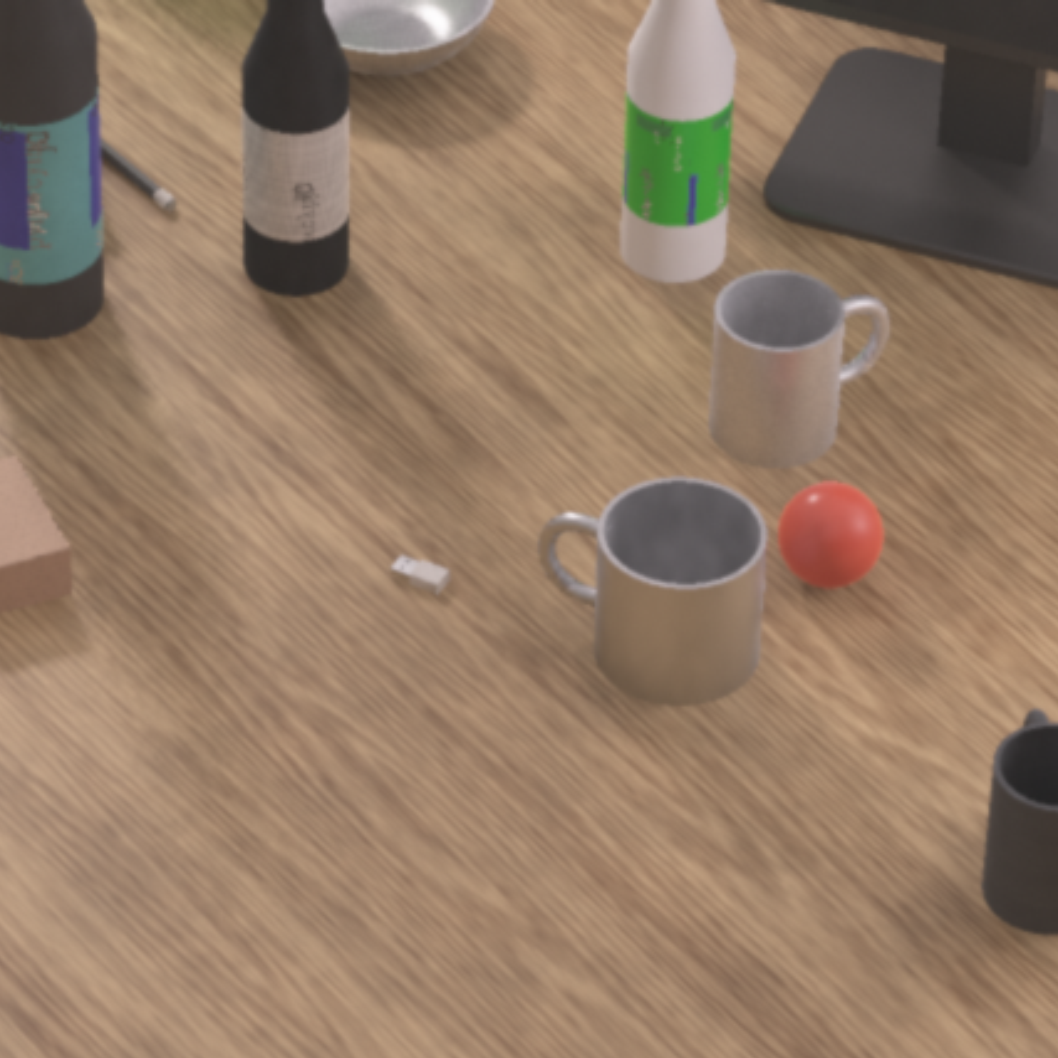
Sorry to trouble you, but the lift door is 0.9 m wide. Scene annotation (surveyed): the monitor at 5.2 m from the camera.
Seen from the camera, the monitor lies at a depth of 5.2 m.
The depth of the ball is 4.78 m.
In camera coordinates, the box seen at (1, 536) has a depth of 4.78 m.
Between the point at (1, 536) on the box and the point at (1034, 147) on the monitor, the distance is 0.94 m.
